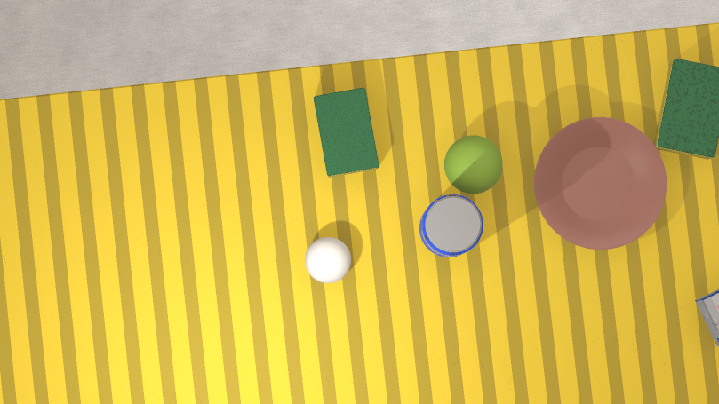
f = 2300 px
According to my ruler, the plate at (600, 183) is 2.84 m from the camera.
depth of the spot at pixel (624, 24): 3.74 m
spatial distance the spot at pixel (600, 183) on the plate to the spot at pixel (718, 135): 0.16 m
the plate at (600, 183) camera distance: 2.84 m
